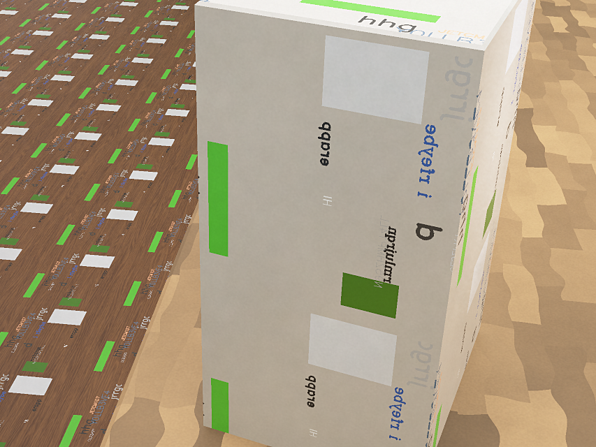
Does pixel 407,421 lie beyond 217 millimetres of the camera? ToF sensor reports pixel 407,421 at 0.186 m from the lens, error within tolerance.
no
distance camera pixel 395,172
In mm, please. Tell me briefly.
It's 160 millimetres away.
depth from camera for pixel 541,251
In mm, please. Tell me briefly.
Depth: 284 millimetres.
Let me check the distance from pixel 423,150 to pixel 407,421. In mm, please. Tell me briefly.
I get 61 millimetres.
